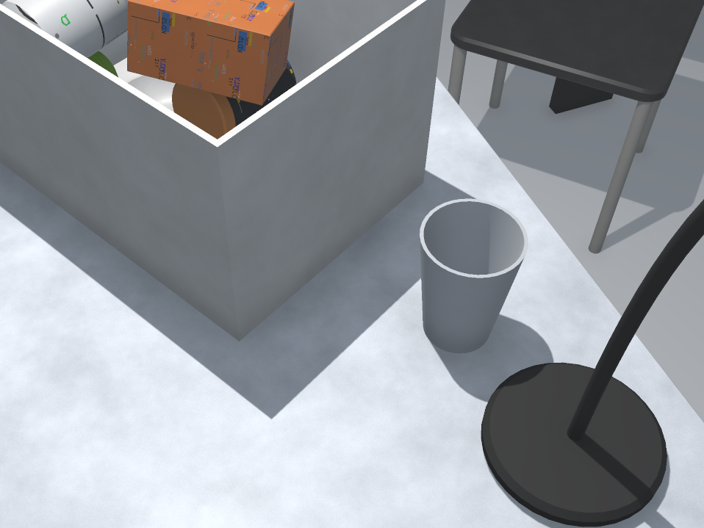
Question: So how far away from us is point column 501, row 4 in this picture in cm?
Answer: 190.9 centimeters

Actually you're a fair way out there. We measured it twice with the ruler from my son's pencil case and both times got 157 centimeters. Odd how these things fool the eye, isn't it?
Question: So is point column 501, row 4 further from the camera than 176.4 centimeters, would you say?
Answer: No

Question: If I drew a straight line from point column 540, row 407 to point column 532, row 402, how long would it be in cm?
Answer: 0.6 centimeters

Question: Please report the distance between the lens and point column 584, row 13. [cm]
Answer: 155.6 centimeters

